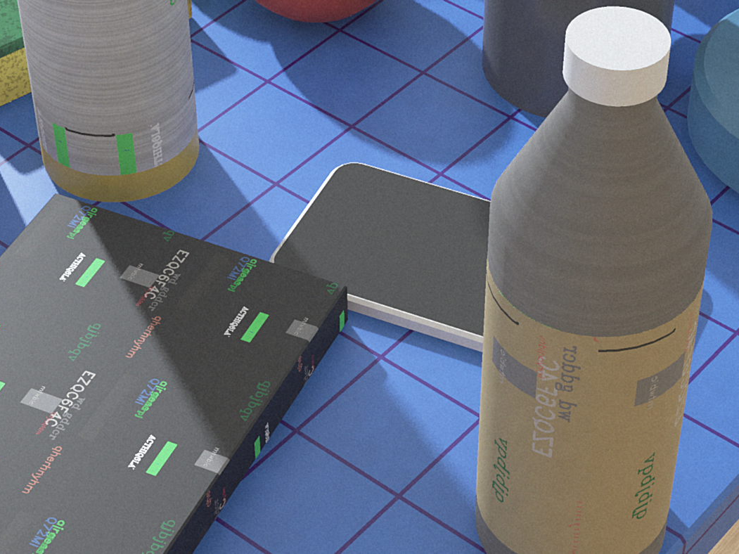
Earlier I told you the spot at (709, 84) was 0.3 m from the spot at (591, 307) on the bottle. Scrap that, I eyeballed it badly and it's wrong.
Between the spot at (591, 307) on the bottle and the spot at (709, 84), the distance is 0.275 m.
